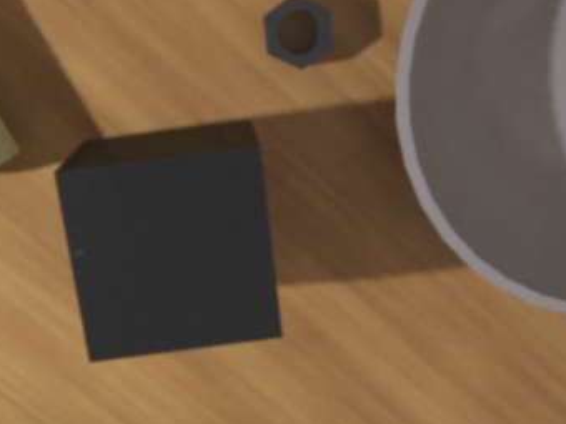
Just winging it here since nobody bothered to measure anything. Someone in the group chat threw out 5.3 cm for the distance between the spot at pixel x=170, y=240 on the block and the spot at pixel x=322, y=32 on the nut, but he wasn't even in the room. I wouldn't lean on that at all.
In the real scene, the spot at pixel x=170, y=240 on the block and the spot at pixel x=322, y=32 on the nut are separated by 6.7 cm, point to point.
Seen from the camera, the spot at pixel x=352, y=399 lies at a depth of 24.3 cm.
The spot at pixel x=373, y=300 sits 23.6 cm from the camera.
